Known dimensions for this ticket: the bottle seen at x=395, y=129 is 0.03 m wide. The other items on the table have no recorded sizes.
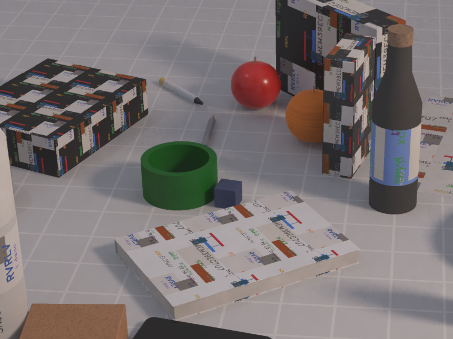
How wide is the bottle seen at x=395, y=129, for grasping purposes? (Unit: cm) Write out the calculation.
Physical size = 3.0 cm (given)
There's nothing to calculate: the width is 3.0 cm.
